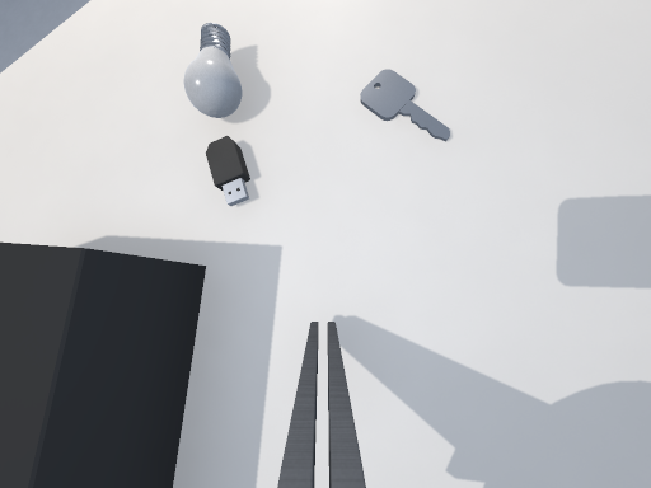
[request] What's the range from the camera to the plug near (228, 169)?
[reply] About 151 millimeters.
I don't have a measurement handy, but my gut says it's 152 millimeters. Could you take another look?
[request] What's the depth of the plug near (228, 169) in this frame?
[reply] I'd say 151 millimeters.
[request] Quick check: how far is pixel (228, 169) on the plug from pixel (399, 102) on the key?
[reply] Roughly 102 millimeters in a straight line.
